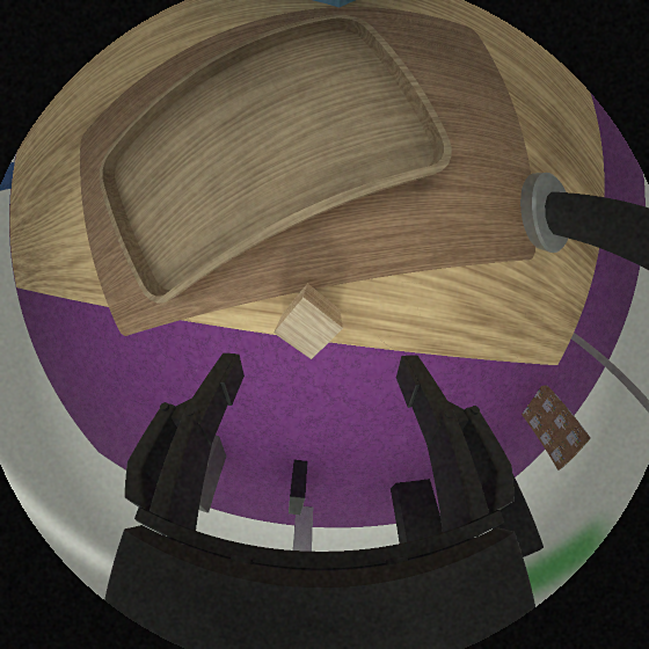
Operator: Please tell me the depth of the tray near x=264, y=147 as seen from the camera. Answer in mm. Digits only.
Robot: 127
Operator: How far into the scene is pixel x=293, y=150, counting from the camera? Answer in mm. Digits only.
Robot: 129
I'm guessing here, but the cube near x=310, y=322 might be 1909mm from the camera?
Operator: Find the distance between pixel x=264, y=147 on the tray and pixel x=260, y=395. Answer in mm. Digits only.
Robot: 1210
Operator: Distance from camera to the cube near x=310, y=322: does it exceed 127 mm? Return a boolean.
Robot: true
